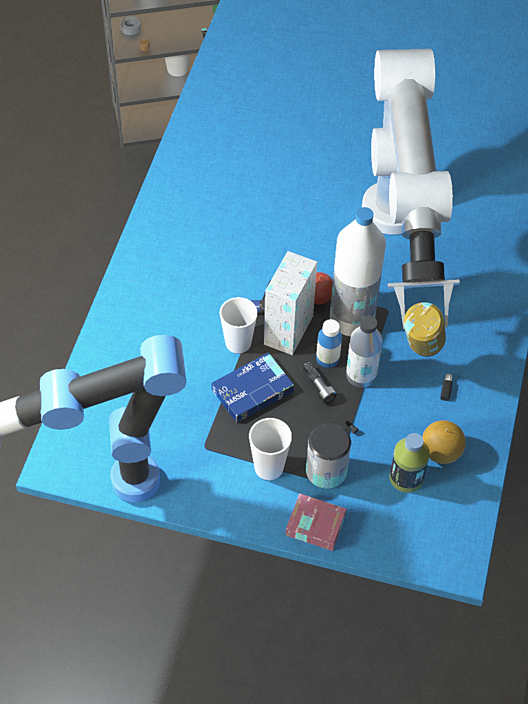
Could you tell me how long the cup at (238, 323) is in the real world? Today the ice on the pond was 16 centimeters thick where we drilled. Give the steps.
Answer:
Distance from the camera ≈ 247.1 cm
Edges: (238, 298), (238, 353)
Apparent size = 353 − 298 = 55 px
Focal length ≈ 1310 px
Real size = distance from the camera × apparent size ÷ focal length = 247.1 × 55 ÷ 1310 = 10.4 cm
